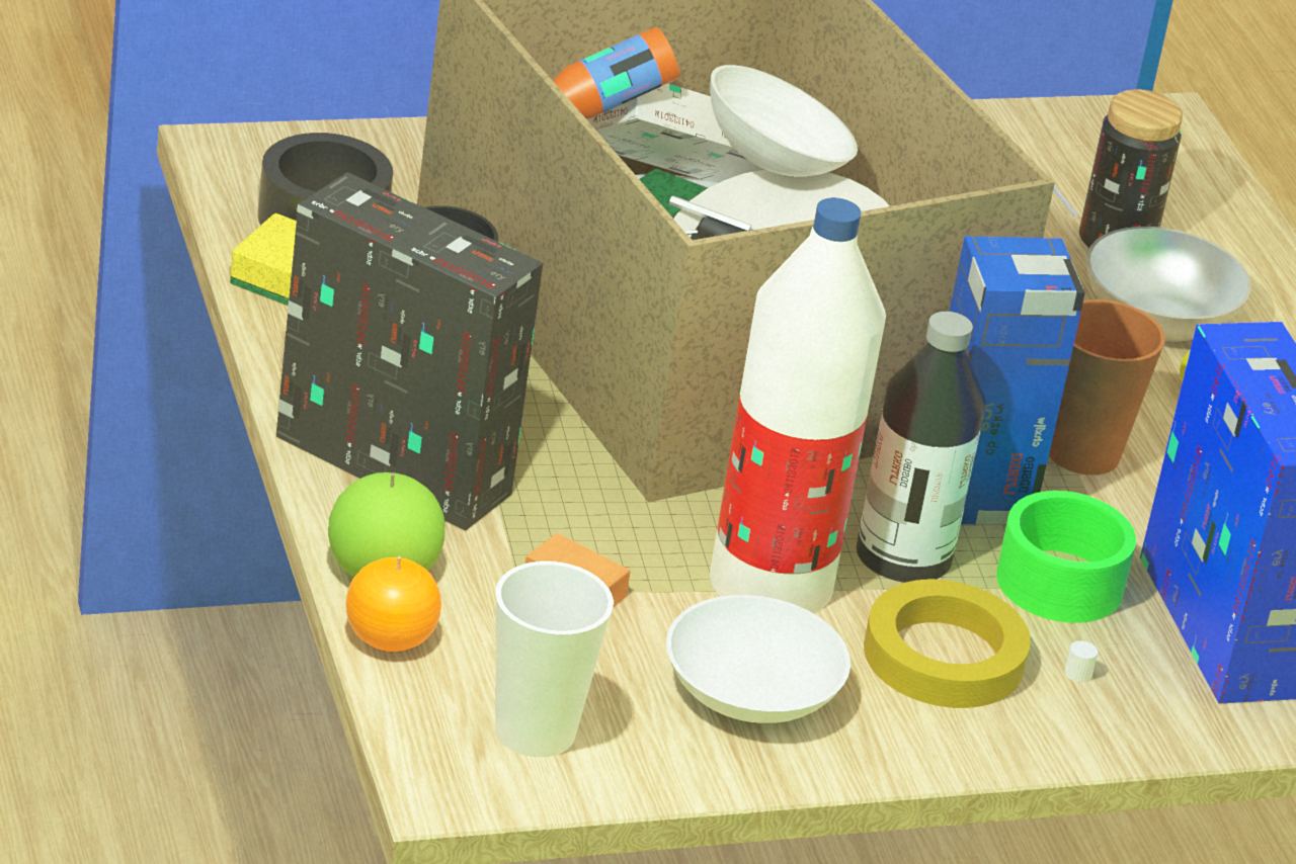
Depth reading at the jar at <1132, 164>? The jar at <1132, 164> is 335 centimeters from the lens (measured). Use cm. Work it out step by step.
Distance ≈ 335.0 cm (given)
There's nothing to calculate: the depth is 335.0 cm.
